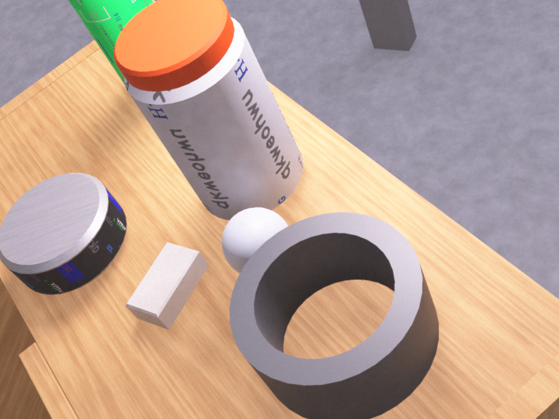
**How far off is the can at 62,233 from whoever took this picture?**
511mm.

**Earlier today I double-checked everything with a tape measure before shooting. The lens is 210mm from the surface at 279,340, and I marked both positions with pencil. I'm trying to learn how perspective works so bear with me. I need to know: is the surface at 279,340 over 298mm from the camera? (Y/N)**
N.

